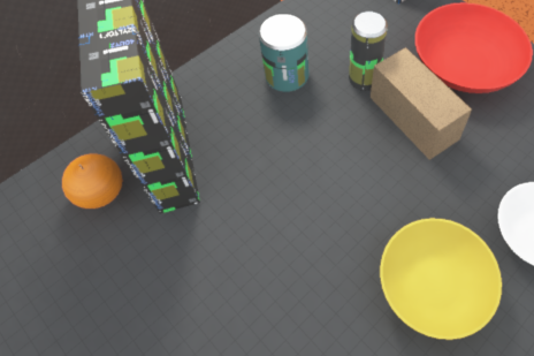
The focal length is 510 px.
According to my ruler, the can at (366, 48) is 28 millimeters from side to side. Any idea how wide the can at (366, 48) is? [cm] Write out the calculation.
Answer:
Physical span = 2.8 cm, as given
So the width is 2.8 cm.
